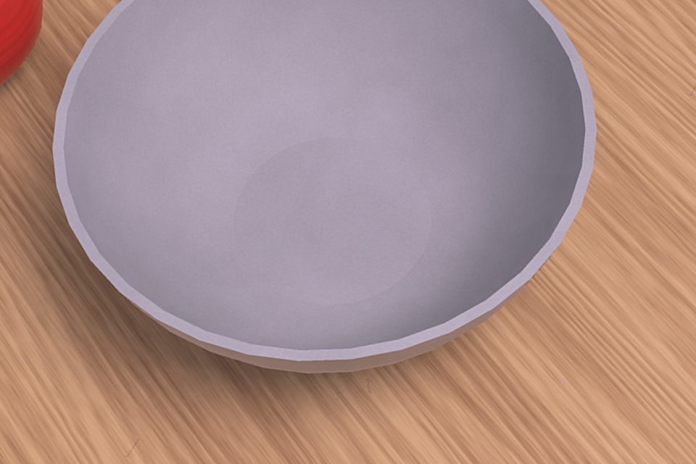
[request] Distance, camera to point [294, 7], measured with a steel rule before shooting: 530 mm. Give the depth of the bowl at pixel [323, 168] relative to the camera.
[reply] about 528 mm
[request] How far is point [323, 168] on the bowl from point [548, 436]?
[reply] about 122 mm
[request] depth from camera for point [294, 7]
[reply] 530 mm
